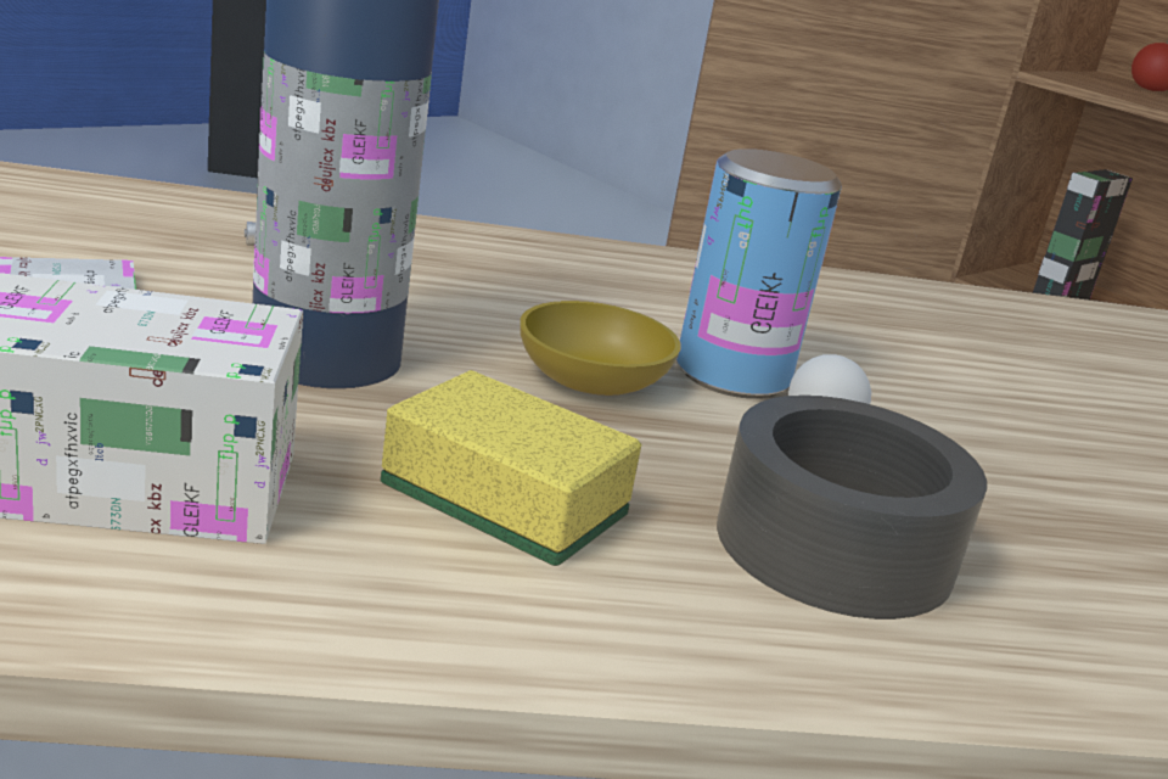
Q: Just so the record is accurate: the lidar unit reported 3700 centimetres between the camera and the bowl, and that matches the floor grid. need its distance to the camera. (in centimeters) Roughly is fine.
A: Roughly 67 centimetres. The 3700 centimetres figure must have the wrong number or unit.
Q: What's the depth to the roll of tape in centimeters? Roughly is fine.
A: 47 centimetres
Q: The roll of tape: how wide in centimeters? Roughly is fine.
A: 10 centimetres
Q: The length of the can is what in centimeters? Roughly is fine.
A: 13 centimetres
